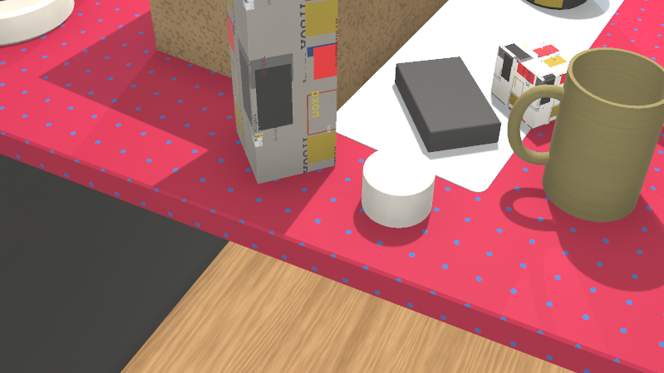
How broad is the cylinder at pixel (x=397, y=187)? Approx. 52 millimeters.
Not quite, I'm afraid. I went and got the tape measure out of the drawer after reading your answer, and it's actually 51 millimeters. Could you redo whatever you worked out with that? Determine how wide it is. 51 millimeters.
